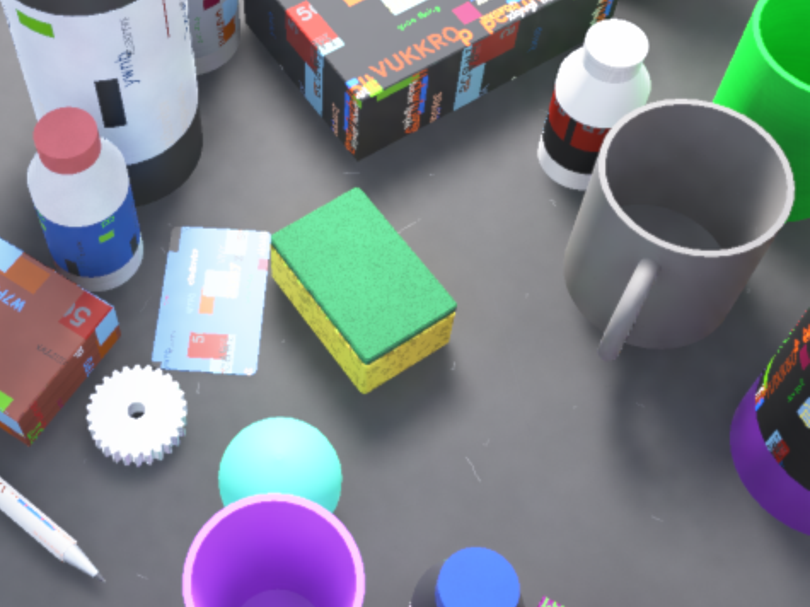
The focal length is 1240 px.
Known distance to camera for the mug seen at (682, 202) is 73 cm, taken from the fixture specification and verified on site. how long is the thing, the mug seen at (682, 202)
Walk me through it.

Depth ≈ 73.0 cm (given)
Opposite edges: (602, 329), (736, 113)
Size in pixels = √((736 − 602)² + (329 − 113)²) = 254 px
Physical size = depth × size in pixels ÷ focal length = 73.0 × 254 ÷ 1240 = 15.0 cm
